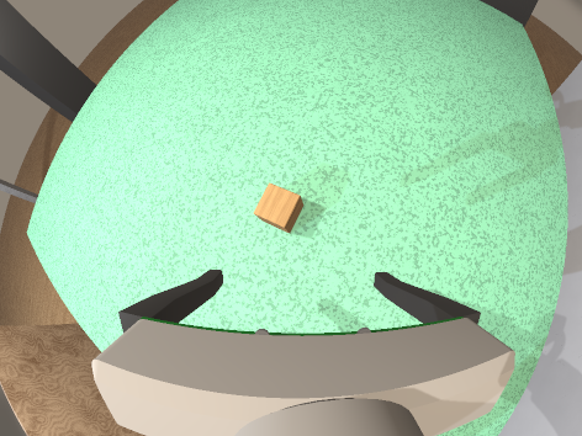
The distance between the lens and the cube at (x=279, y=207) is 230 mm.
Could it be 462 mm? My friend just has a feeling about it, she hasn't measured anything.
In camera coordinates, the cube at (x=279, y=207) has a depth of 230 mm.
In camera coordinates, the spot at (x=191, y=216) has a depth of 282 mm.
